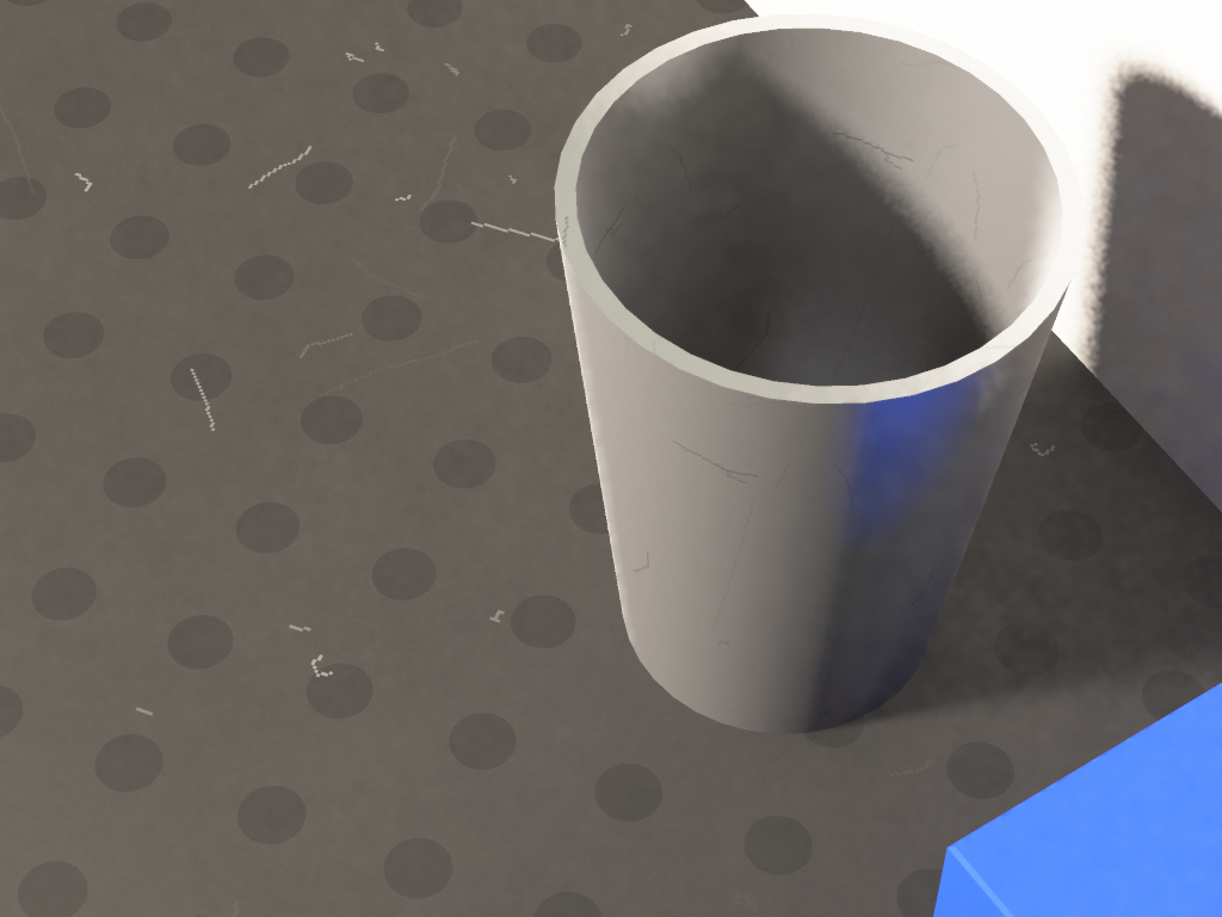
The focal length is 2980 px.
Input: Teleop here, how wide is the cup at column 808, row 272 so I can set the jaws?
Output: Around 0.07 m across.
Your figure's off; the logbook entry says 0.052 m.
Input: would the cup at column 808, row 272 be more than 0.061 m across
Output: No
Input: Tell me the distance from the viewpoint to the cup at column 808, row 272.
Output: It's 0.352 m away.
